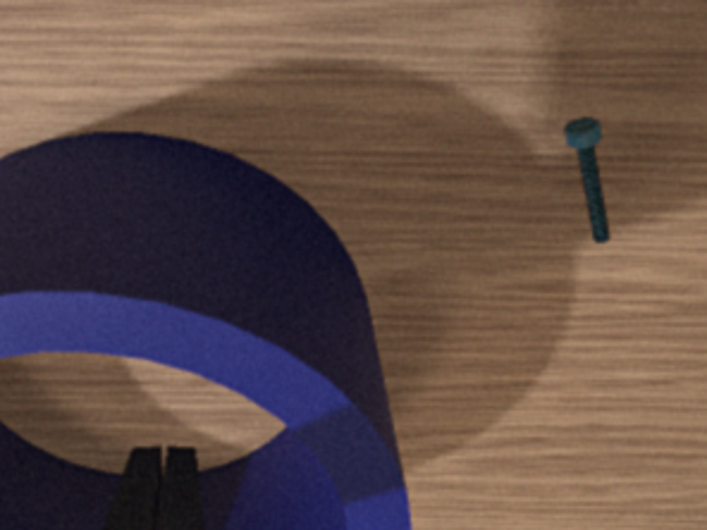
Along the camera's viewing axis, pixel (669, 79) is 14cm out.
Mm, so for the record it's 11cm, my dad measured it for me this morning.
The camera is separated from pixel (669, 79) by 11cm.
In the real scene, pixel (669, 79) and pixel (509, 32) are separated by 2cm, point to point.
